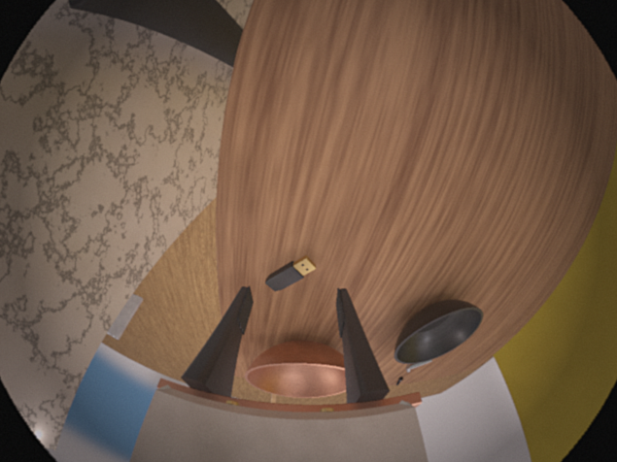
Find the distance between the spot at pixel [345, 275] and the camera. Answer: About 17 centimetres.
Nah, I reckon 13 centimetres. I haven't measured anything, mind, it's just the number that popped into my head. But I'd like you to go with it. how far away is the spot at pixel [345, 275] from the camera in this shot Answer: About 17 centimetres.
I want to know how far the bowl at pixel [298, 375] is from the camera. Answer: About 24 centimetres.
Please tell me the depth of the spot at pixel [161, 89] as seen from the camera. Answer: About 31 centimetres.
